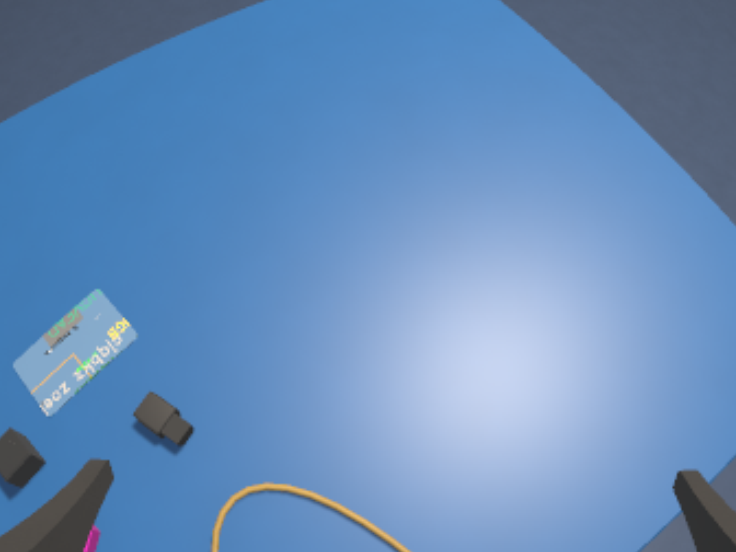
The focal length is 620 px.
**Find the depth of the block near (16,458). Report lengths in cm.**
33.3 centimetres

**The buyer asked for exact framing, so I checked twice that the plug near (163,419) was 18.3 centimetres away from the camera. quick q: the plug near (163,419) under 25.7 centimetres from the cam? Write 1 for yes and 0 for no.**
1

